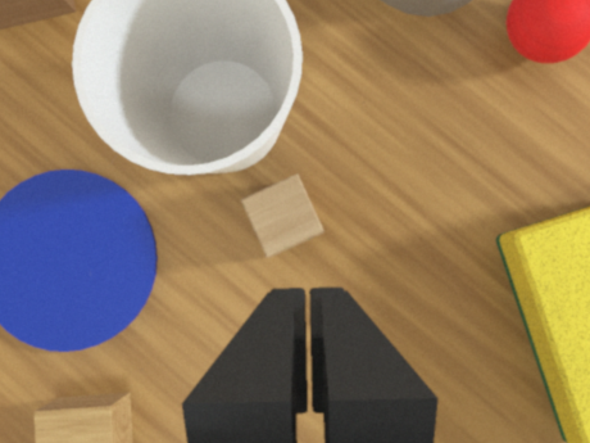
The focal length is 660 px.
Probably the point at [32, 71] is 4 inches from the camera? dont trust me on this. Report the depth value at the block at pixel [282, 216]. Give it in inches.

11.6

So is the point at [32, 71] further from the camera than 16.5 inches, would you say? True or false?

False.

